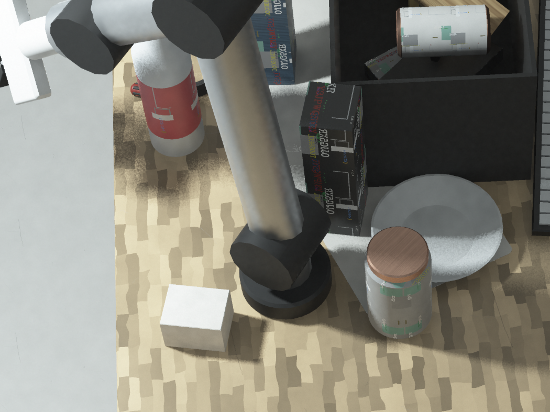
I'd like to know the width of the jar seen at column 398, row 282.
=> About 0.08 m.
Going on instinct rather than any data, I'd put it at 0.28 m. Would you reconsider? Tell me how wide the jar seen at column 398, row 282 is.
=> About 0.08 m across.
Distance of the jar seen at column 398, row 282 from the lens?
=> It's 2.12 m away.
